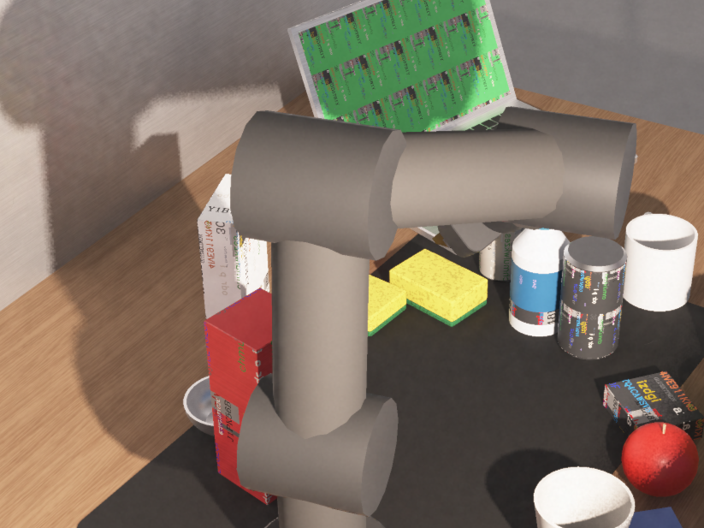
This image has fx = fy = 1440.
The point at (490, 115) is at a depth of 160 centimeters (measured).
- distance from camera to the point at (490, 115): 160 centimeters.
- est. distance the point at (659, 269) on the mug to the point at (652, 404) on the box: 16.4 centimeters.
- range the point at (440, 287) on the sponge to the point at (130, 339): 28.2 centimeters.
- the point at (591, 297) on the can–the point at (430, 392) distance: 15.7 centimeters.
